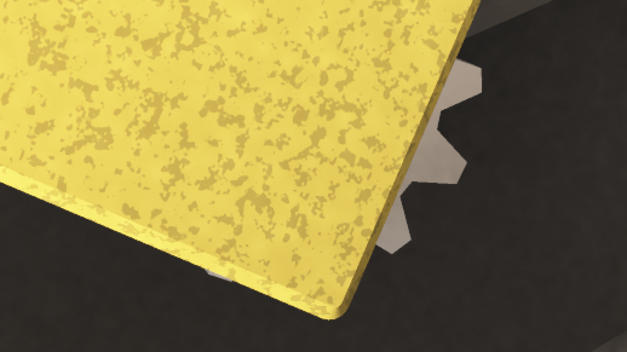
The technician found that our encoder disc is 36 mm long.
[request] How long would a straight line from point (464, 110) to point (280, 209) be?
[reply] Estimated: 122 mm.
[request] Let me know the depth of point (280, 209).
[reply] About 530 mm.
